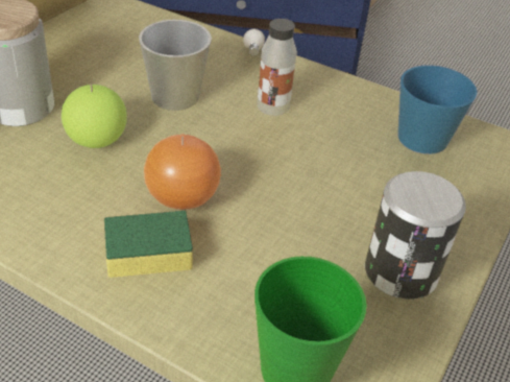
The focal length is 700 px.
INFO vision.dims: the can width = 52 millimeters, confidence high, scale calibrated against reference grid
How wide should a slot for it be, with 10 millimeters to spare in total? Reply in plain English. It works out to 62 millimeters.
